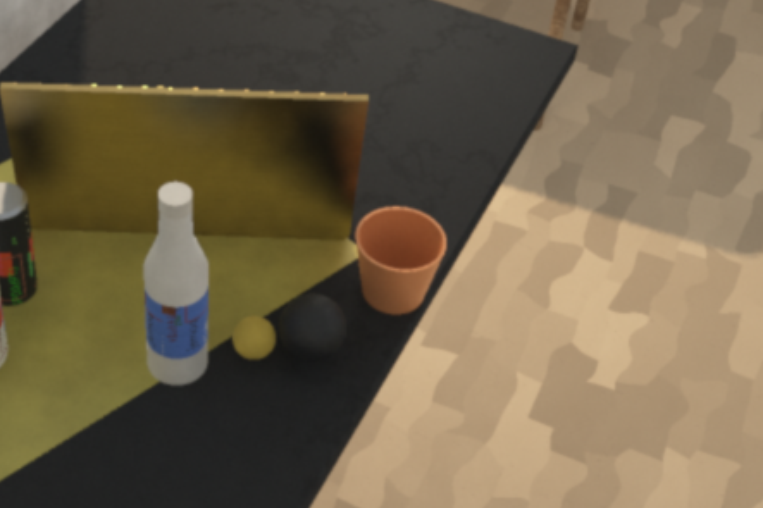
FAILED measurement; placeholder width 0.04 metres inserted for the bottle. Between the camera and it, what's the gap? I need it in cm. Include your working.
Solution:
Real span ≈ 5.7 cm
Edge pixels: (145, 284), (207, 284)
Span in the image = 207 − 145 = 62 px
Focal length ≈ 1330 px
Depth = focal length × real span / span in the image = 1330 × 5.7 / 62 = 122.3 cm
